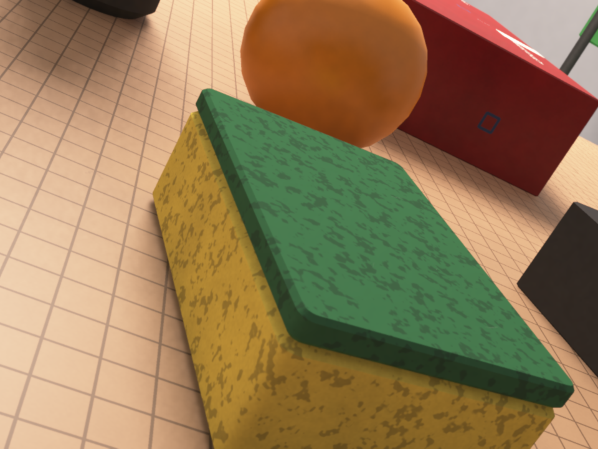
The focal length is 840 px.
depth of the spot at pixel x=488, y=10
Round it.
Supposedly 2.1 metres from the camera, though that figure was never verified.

2.9 metres

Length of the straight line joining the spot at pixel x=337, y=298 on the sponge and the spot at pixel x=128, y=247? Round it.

0.07 metres

